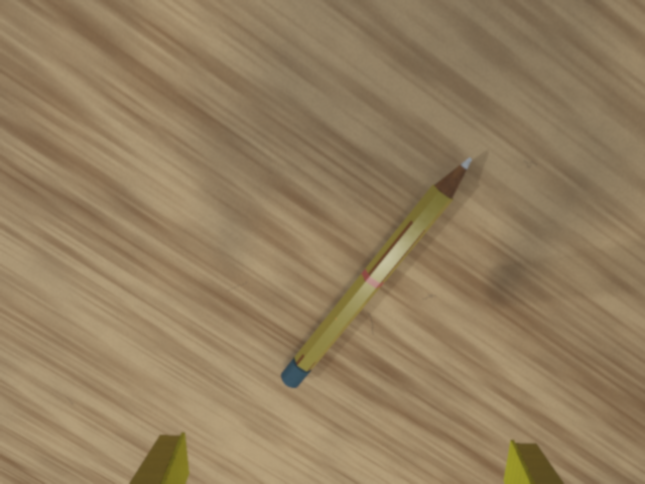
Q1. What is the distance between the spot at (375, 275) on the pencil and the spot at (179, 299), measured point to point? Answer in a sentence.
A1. It's about 8.5cm.

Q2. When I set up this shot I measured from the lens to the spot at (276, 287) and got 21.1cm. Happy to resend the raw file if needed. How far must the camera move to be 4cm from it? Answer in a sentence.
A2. That comes to 17.1cm.

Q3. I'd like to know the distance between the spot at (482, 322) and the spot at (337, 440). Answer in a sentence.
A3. It comes to 8.8cm.

